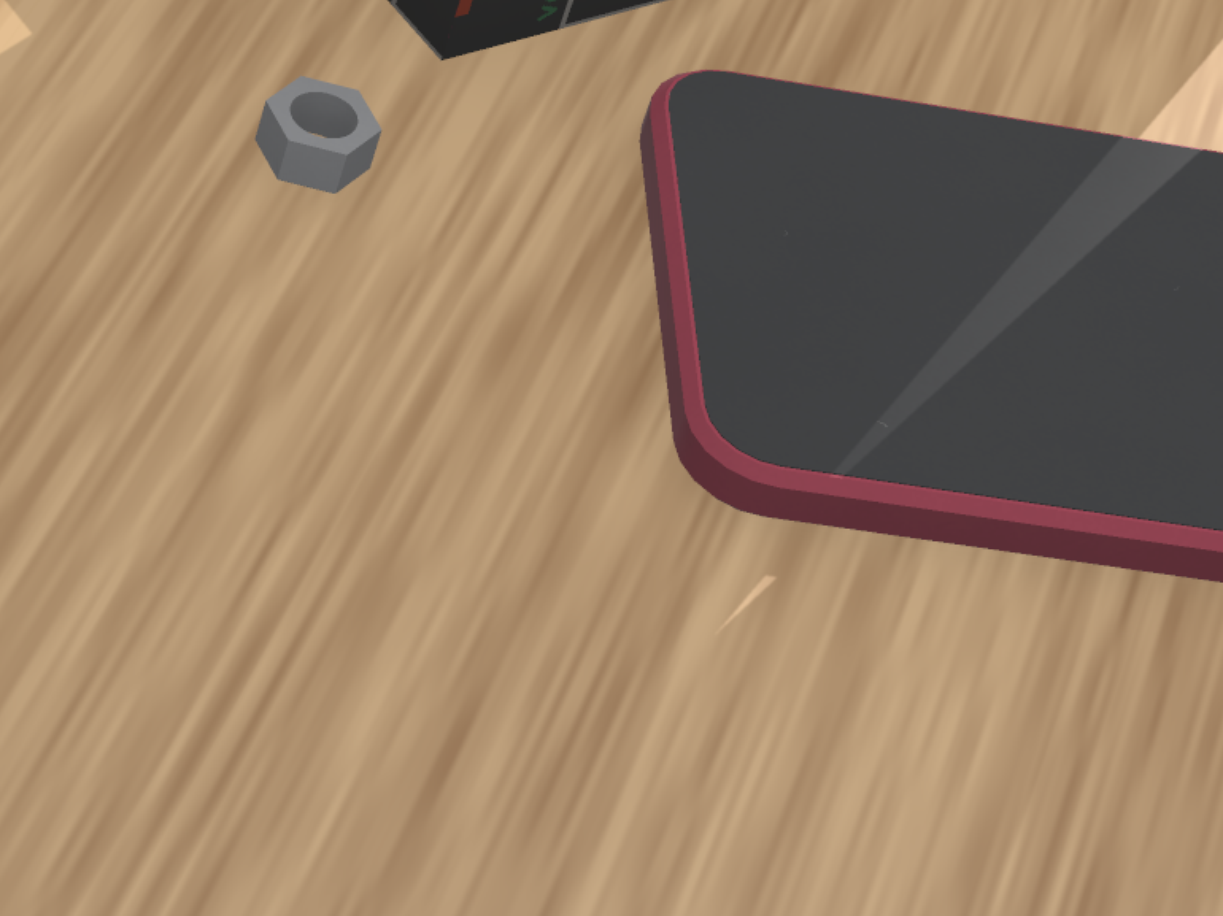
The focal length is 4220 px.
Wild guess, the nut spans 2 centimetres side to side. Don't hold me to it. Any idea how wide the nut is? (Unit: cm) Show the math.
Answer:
Distance from the camera ≈ 51.9 cm
Edge pixels: (261, 120), (375, 149)
Span in pixels = sqrt((375 - 261)^2 + (149 - 120)^2) = 118 px
Actual span = distance from the camera * span in pixels / focal length = 51.9 * 118 / 4220 = 1.5 cm
